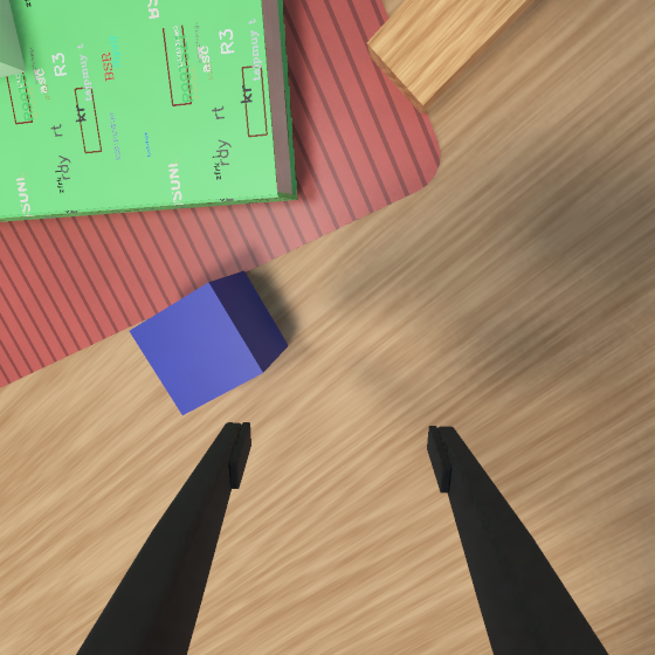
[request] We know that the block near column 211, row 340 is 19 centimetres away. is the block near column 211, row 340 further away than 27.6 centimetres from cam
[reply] no
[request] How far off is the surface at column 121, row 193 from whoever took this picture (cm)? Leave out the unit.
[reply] 19
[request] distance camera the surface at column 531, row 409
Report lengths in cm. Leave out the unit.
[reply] 21.8
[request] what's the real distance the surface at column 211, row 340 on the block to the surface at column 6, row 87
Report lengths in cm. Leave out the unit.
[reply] 12.9
